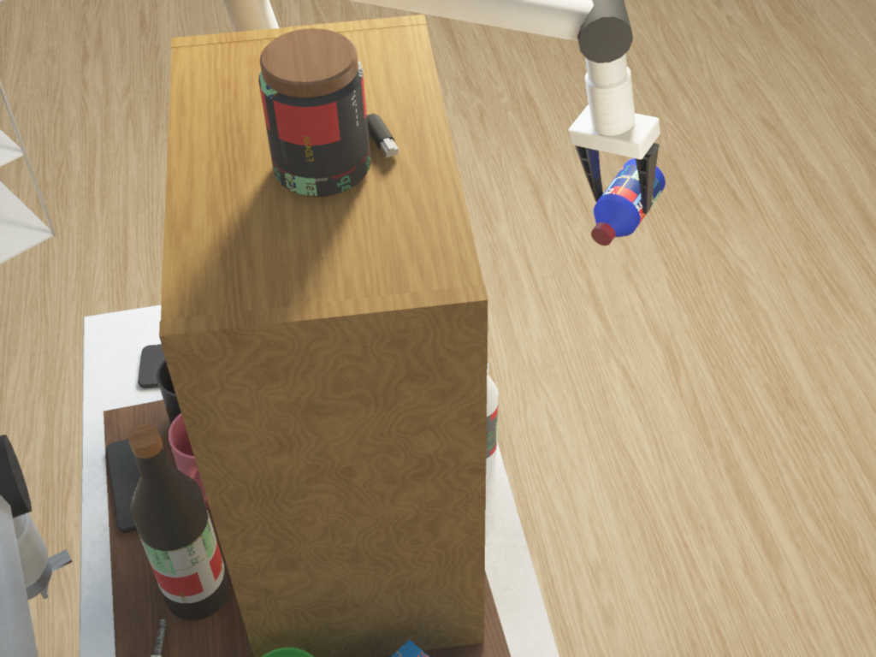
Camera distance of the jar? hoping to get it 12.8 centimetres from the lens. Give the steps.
Physical size ≈ 13.8 cm
Endpoints: (303, 29), (329, 195)
Apparent size = √((329 - 303)² + (195 - 29)²) = 168 px
Focal length ≈ 1160 px
Distance = focal length · physical size / apparent size = 1160 · 13.8 / 168 = 95.3 cm
